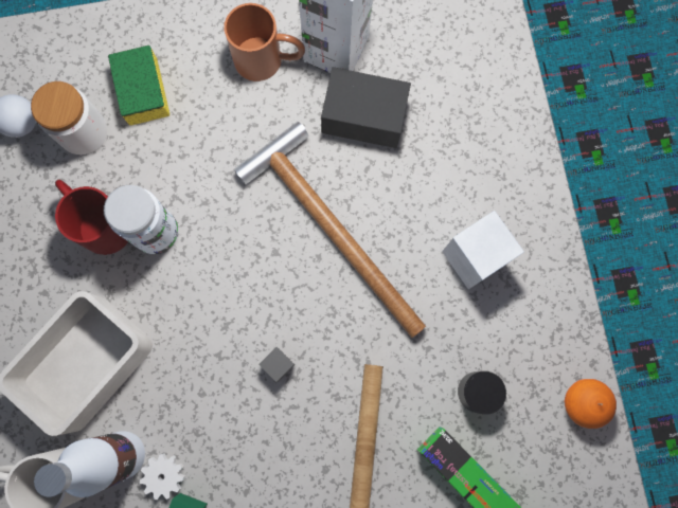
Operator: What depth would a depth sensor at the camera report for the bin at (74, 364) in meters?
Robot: 0.911 m
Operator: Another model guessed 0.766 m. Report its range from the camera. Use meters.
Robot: 0.911 m
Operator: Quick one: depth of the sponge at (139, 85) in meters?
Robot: 0.941 m
